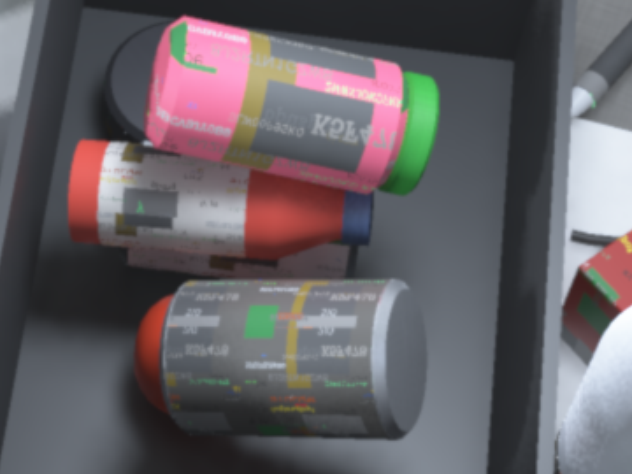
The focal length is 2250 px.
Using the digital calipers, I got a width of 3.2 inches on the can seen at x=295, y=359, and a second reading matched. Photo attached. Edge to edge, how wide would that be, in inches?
3.2 inches
